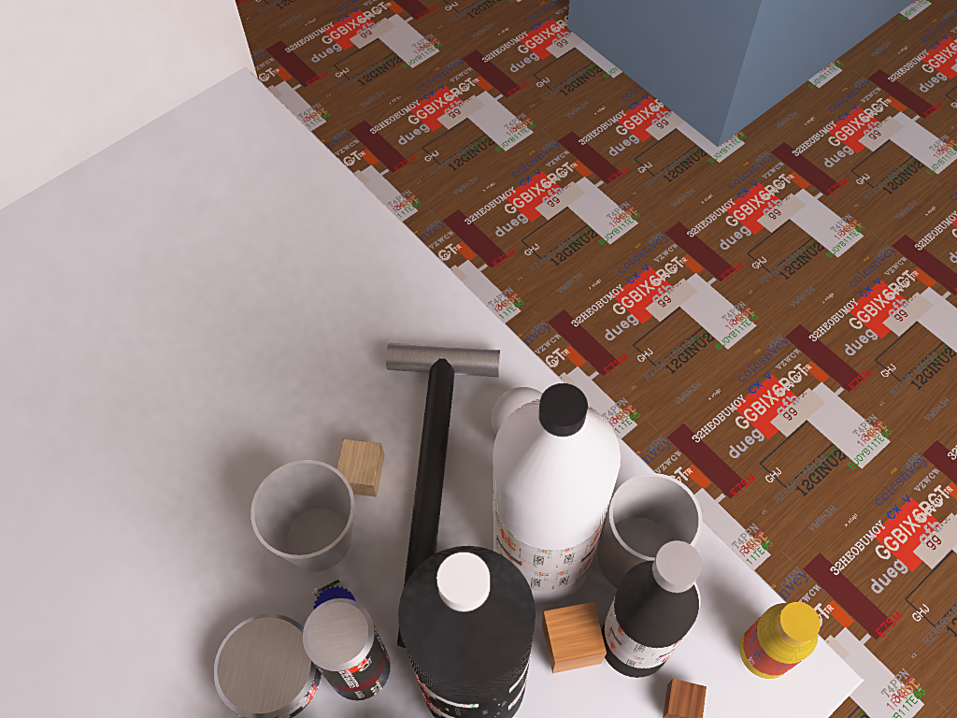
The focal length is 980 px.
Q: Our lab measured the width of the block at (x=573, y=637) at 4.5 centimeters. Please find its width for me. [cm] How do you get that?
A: Actual size = 4.5 cm (given)
There's nothing to calculate: the width is 4.5 cm.
